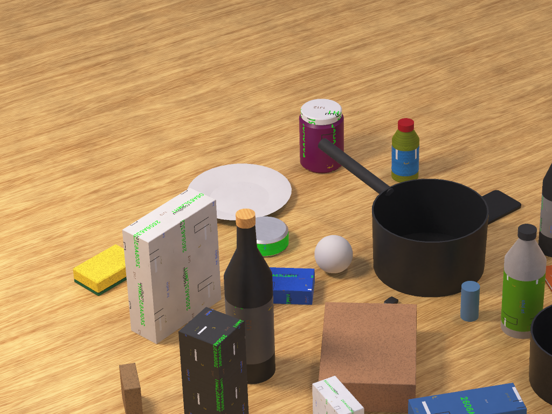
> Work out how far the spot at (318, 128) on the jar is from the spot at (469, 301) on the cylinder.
0.53 m
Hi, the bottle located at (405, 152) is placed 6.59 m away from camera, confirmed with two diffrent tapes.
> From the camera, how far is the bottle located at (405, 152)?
6.59 m
